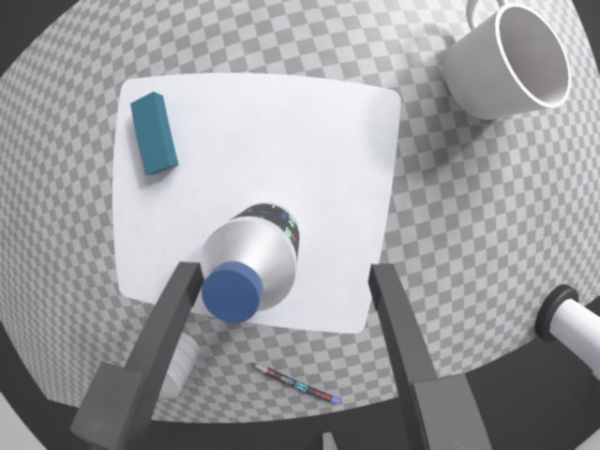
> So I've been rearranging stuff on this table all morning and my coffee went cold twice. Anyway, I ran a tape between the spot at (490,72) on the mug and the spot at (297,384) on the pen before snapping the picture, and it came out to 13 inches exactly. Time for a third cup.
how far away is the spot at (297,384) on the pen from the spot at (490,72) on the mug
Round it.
13 inches
